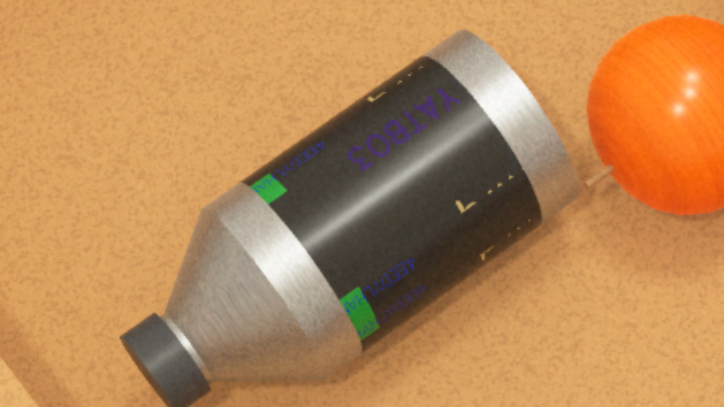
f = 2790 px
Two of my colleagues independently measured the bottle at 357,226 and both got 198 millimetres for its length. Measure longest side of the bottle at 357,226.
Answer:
198 millimetres
